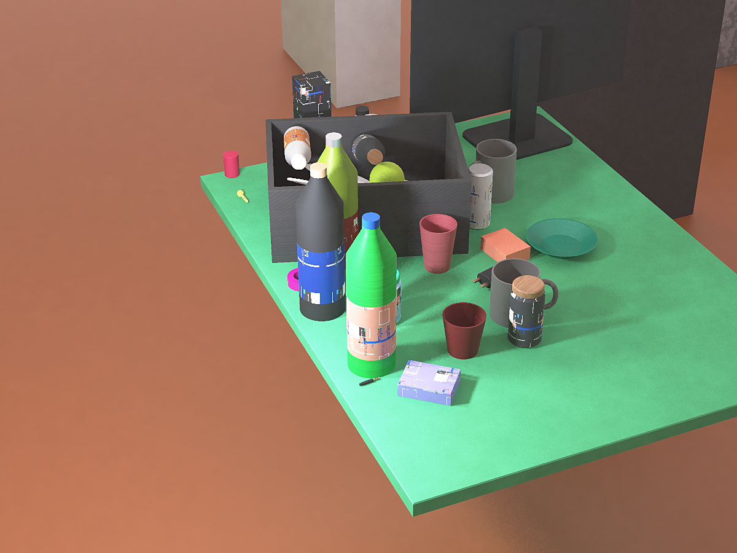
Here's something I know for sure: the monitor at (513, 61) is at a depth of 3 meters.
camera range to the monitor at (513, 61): 3 meters.
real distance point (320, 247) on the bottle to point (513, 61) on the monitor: 0.8 meters.
